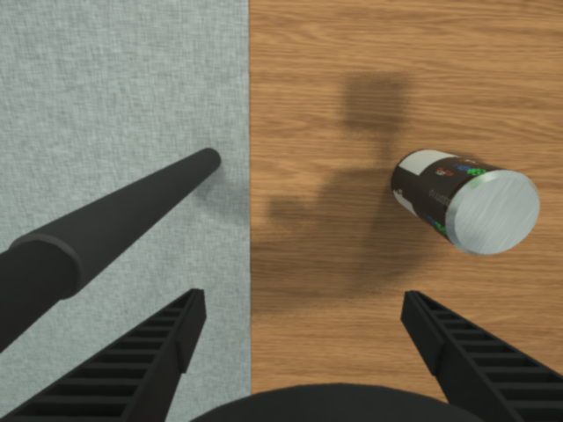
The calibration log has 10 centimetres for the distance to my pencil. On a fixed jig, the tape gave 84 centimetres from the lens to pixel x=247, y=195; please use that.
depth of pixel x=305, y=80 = 21 centimetres
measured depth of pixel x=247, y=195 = 84 centimetres
